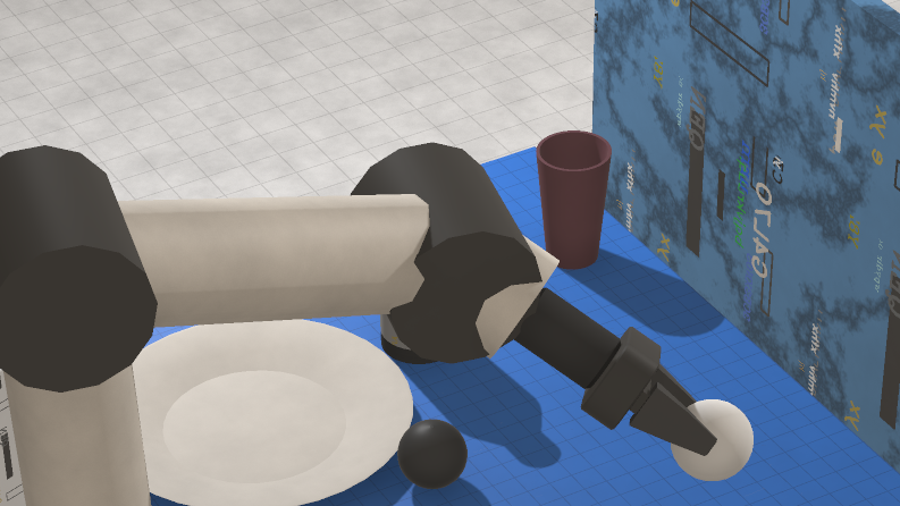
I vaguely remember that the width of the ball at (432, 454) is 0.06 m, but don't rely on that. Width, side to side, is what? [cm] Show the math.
Depth: about 245.4 cm
Opposite edges: (397, 453), (467, 453)
Apparent size = 467 - 397 = 70 px
Focal length: about 3050 px
Physical size = depth * apparent size / focal length = 245.4 * 70 / 3050 = 5.6 cm
